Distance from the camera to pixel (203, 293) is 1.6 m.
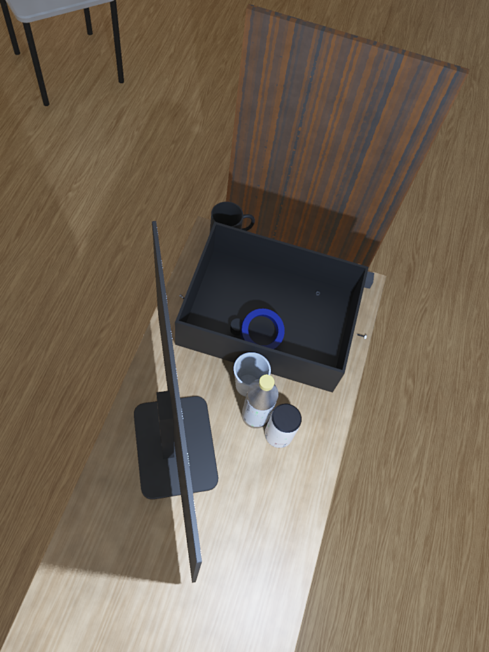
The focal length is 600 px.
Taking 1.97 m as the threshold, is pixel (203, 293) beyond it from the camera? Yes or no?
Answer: No.
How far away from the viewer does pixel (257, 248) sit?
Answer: 1.6 m from the camera.
